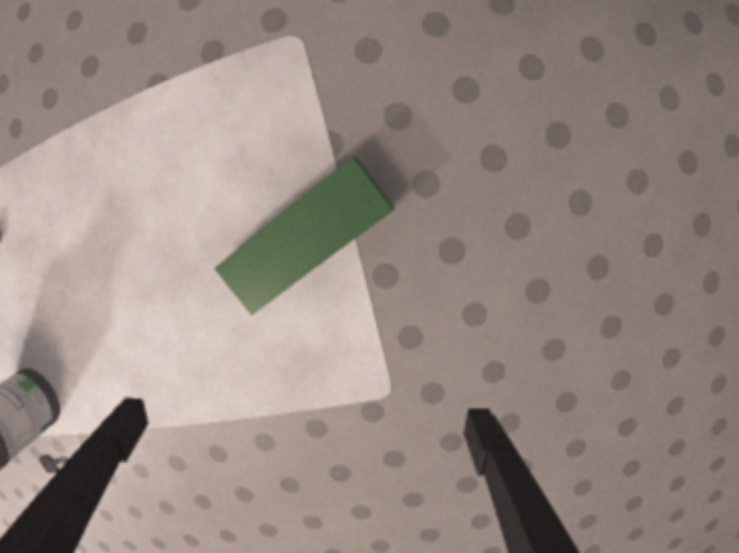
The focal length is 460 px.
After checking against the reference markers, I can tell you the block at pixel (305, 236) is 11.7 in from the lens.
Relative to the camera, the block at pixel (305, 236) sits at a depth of 11.7 in.
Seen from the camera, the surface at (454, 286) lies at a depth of 12.8 in.
